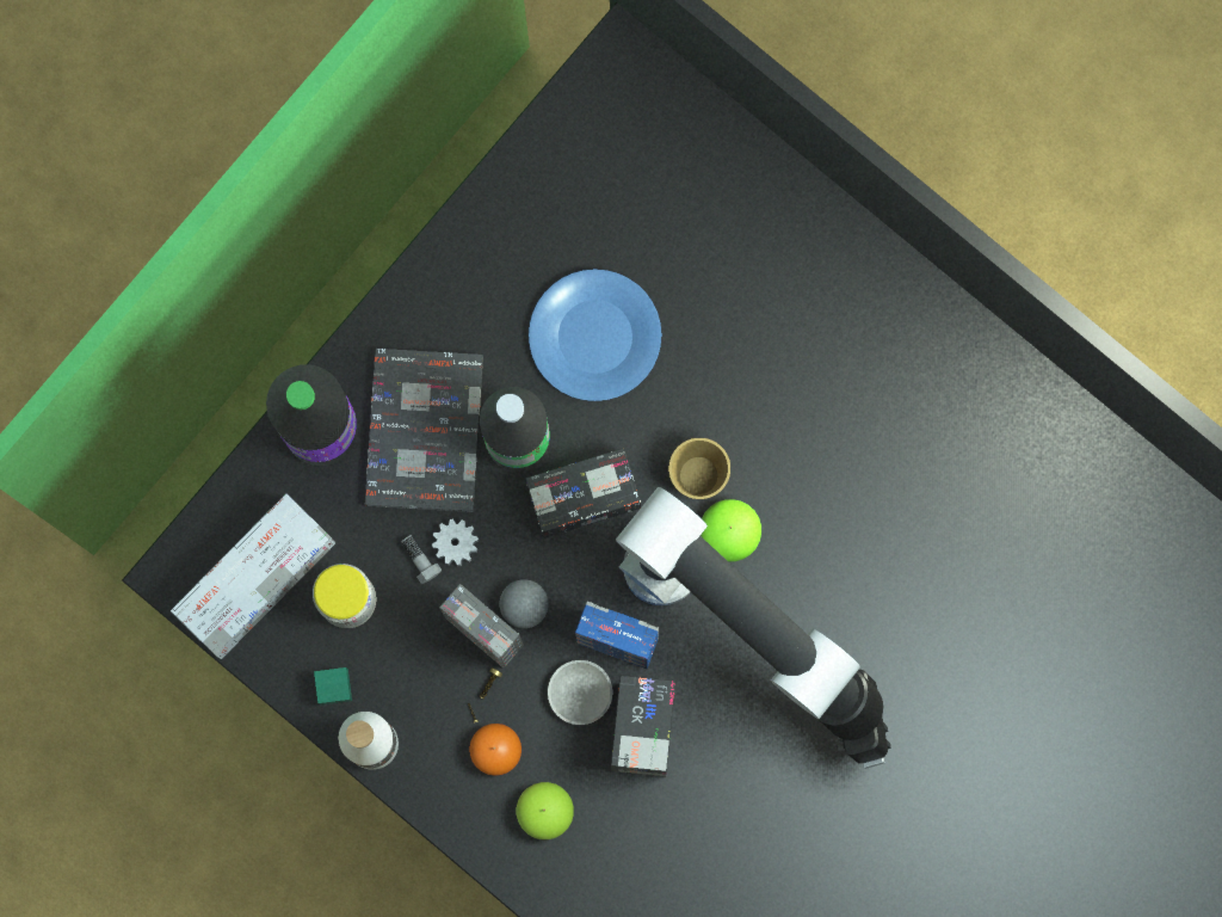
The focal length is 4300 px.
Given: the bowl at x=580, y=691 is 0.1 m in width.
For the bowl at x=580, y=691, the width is 0.1 m.
